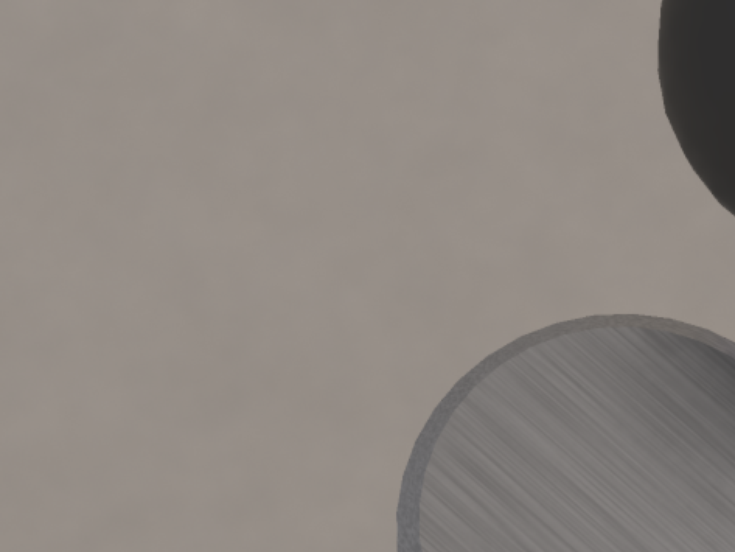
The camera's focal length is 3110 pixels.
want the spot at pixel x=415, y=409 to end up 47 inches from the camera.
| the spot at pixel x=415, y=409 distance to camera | 55.3 inches. |
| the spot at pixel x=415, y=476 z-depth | 20.1 inches. |
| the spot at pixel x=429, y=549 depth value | 19.8 inches. |
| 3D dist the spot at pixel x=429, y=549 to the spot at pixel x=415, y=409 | 35.5 inches. |
